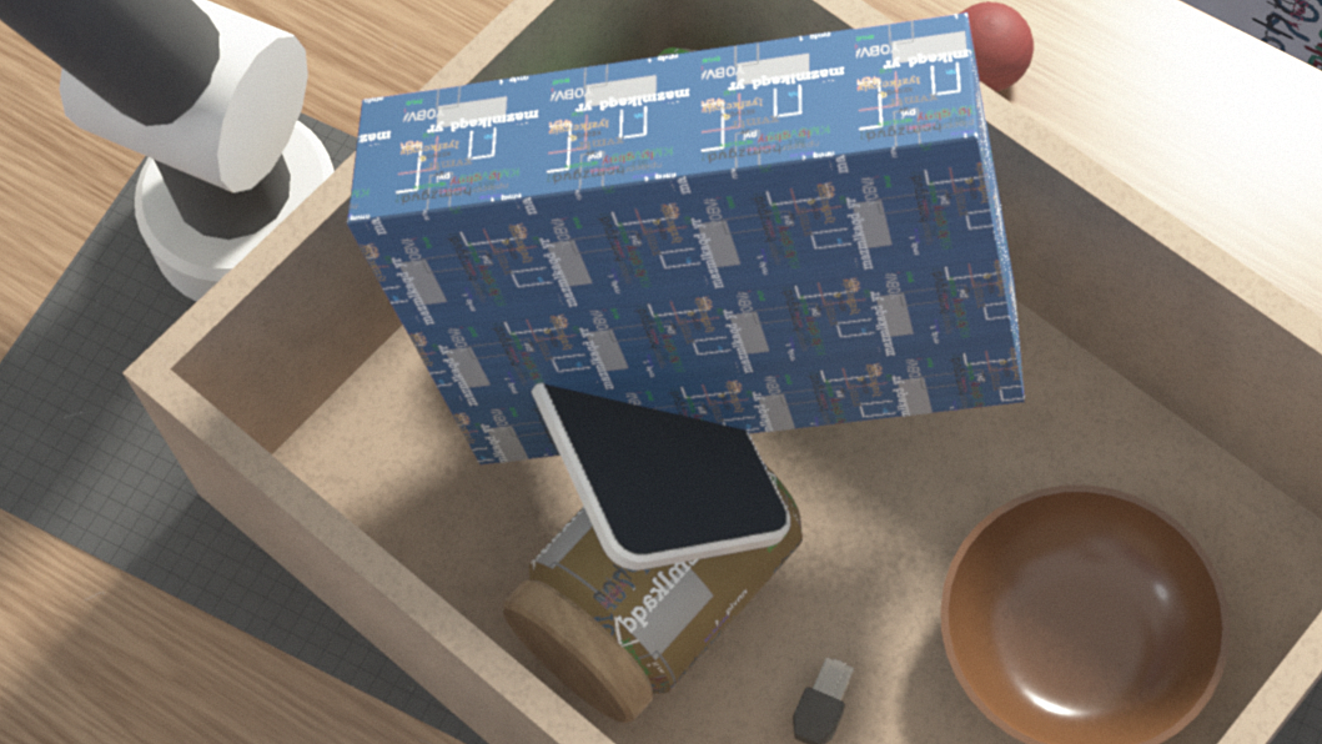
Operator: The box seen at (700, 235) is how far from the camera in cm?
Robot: Seen from the camera, the box seen at (700, 235) lies at a depth of 76.5 centimeters.
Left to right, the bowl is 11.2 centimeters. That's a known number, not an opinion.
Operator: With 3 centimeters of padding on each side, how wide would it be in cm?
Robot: It works out to 17.2 centimeters.
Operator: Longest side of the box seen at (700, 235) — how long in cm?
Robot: The overall length of the box seen at (700, 235) works out to 21.5 centimeters.
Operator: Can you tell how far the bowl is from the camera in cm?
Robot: The distance between the lens and the bowl is 91 centimeters.
